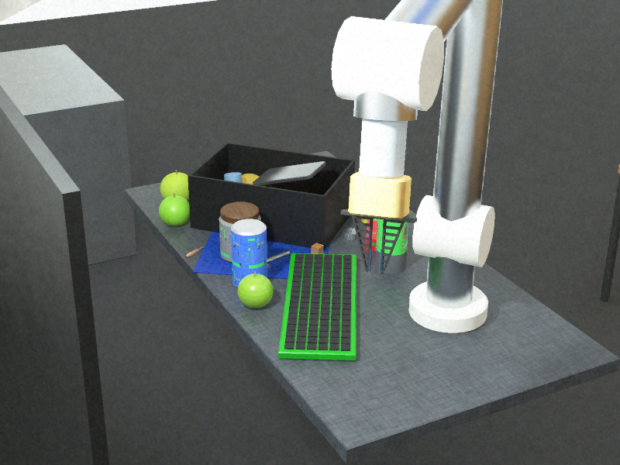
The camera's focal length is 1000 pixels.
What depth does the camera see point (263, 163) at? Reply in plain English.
Point (263, 163) sits 223 cm from the camera.
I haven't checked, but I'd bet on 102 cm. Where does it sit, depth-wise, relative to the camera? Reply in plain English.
The camera is separated from point (263, 163) by 223 cm.
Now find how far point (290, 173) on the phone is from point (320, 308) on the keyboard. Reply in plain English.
Point (320, 308) on the keyboard and point (290, 173) on the phone are 39 cm apart.
